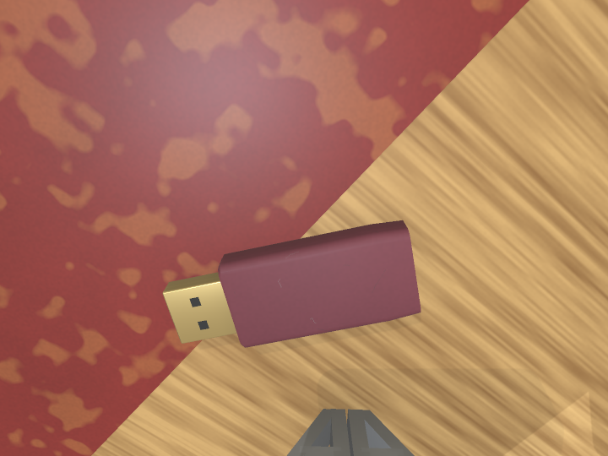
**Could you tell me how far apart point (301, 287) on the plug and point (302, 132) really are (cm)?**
Approximately 2.8 cm.

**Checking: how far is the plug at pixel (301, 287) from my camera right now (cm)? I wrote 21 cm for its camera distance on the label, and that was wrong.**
The camera is 8.4 cm from the plug at pixel (301, 287).

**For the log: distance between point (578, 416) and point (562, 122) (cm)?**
Roughly 6.9 cm in a straight line.

